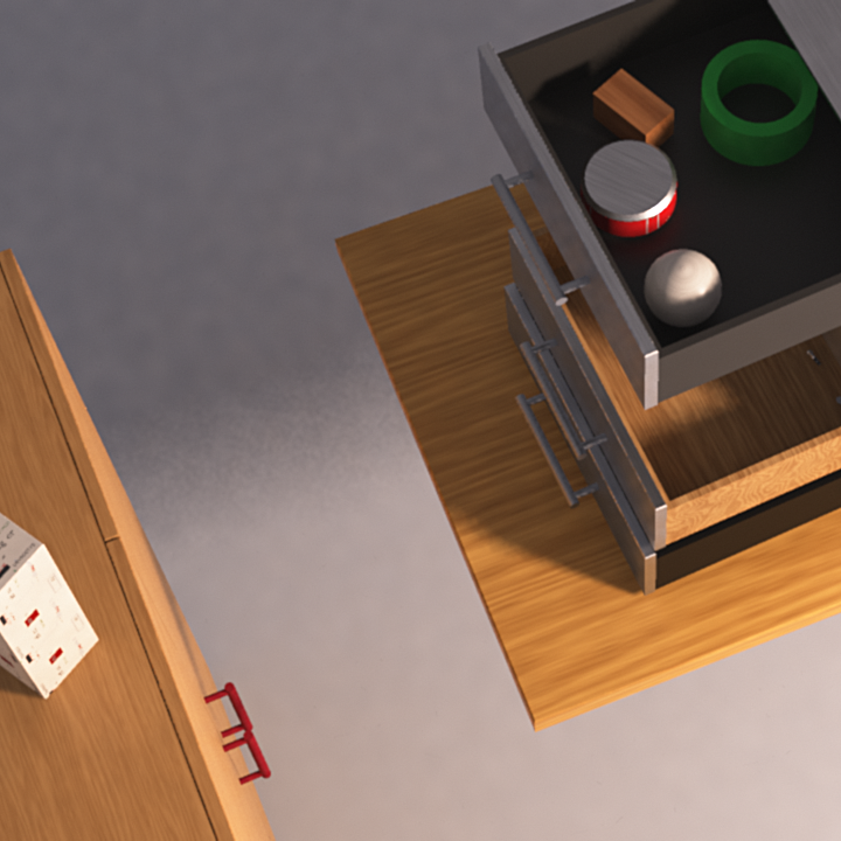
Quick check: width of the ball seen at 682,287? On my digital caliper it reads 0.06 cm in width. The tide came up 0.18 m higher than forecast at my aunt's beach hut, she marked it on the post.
It looks closer to 0.06 m, so I'd double-check that 0.06 cm.
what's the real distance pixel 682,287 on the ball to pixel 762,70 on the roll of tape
Somewhere around 0.27 m.
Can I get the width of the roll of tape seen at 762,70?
Just about 0.1 m.
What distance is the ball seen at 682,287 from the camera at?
1.96 m, roughly.
